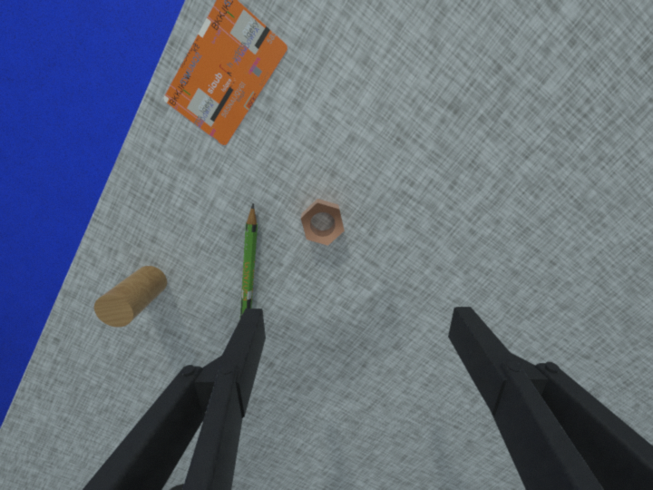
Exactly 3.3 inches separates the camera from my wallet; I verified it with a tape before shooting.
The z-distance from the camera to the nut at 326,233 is 9.6 inches.
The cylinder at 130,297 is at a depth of 8.7 inches.
